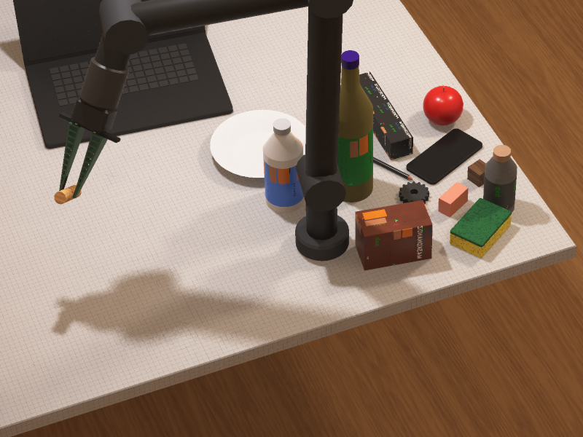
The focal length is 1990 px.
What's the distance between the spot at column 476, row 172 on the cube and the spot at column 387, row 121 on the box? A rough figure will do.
~0.2 meters
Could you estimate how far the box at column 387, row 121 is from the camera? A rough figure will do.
~3.6 meters
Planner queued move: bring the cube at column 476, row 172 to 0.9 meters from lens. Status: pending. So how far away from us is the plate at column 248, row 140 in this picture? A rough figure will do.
~3.6 meters
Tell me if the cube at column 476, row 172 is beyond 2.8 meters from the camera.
Yep
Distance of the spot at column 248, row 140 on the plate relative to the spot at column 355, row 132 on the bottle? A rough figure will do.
~0.3 meters
